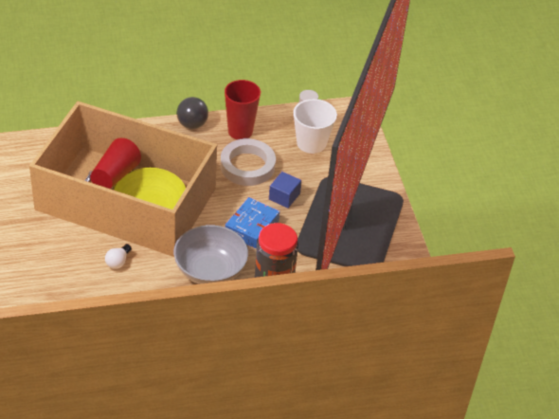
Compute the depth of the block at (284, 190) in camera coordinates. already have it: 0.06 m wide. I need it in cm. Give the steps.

True size = 6.0 cm (your figure)
Edge pixels: (272, 183), (297, 195)
Size in pixels = sqrt((297 - 272)^2 + (195 - 183)^2) = 28 px
Focal length ≈ 1260 px
Depth = focal length * true size / size in pixels = 1260 * 6.0 / 28 = 270.0 cm
